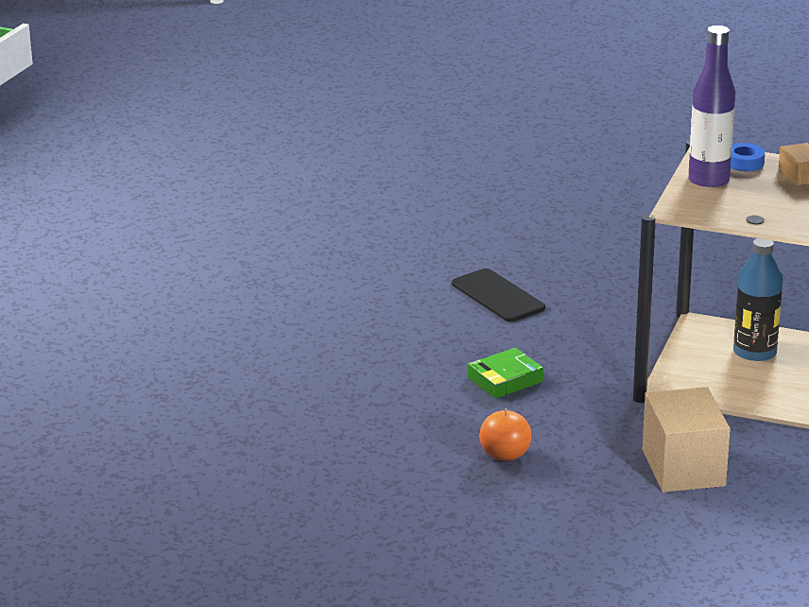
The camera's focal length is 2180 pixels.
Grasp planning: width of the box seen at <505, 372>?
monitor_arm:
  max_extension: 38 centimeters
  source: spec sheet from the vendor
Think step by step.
Depth ≈ 321.7 cm
Edge pixels: (476, 383), (536, 362)
Apparent span = √((536 - 476)² + (383 - 362)²) = 64 px
Physical span = depth · apparent span / focal length = 321.7 · 64 / 2180 = 9.4 cm
